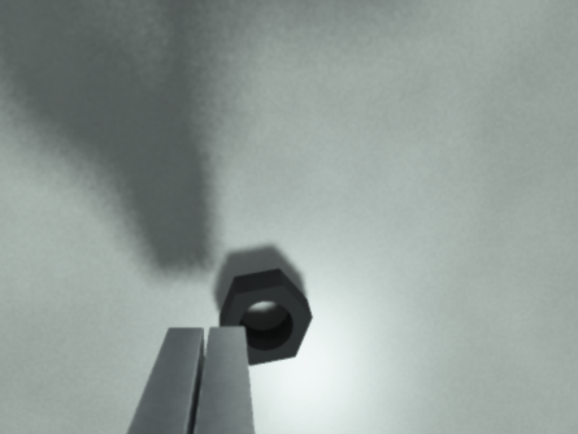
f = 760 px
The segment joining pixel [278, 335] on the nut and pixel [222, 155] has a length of 0.038 m.
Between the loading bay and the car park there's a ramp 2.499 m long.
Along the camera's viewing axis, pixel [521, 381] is 0.169 m out.
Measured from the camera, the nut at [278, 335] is 0.155 m away.
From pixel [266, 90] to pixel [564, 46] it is 0.057 m.
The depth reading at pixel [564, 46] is 0.145 m.
